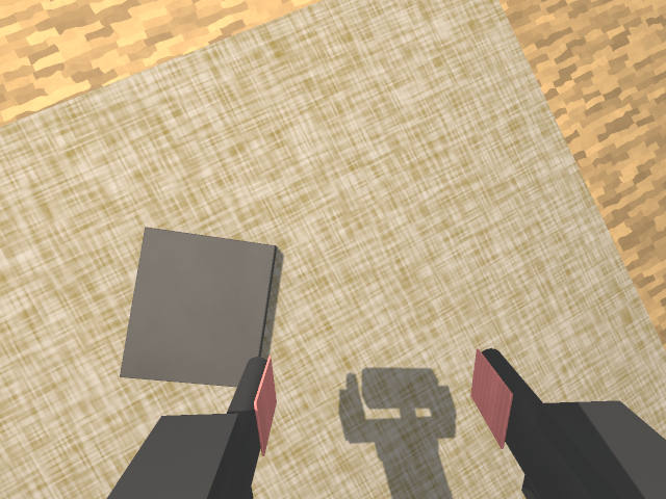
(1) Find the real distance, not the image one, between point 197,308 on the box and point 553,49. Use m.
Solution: roughly 1.759 m
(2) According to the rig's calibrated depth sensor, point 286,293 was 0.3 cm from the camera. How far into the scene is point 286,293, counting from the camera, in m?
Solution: That 0.3 cm doesn't fit this picture. I'd estimate 0.297 m.
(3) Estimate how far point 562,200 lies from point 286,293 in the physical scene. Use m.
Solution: roughly 0.333 m
